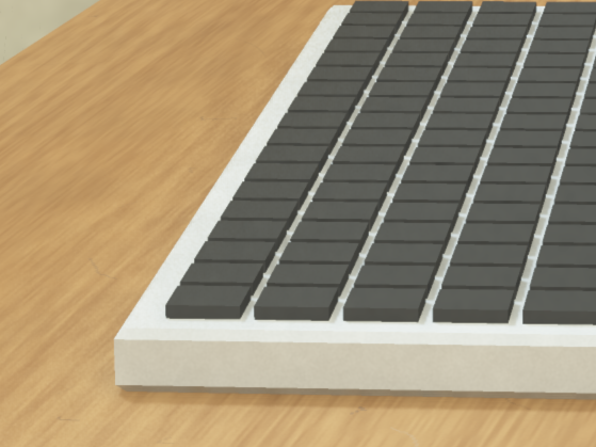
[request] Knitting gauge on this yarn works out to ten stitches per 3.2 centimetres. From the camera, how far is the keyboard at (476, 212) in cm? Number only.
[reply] 88.6
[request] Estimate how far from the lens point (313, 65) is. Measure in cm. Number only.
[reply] 106.4
